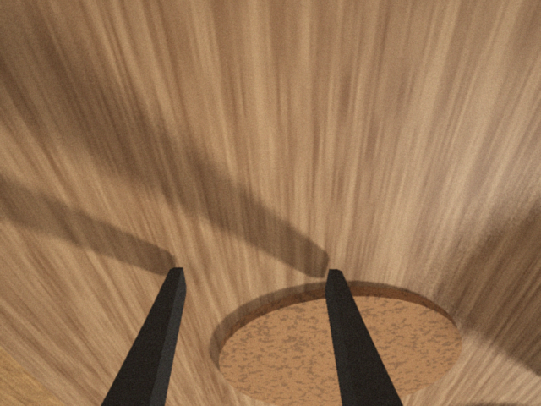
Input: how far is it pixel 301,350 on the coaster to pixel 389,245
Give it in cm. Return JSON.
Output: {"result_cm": 6.1}
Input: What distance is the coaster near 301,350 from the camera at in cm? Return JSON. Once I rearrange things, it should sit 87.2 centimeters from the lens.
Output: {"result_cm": 14.1}
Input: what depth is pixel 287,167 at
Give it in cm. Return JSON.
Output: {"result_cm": 8.9}
